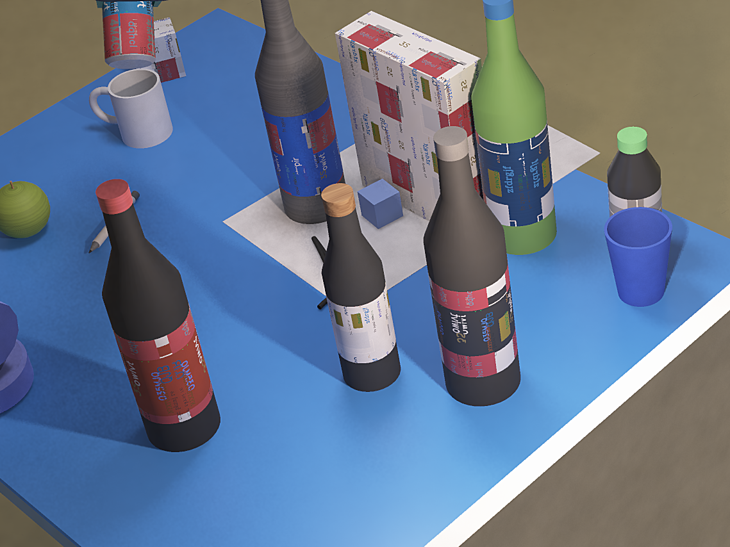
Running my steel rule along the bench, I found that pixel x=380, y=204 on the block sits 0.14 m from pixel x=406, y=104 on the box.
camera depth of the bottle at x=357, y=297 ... 1.65 m
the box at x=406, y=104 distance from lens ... 1.84 m
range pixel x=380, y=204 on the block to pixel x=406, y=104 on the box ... 0.14 m
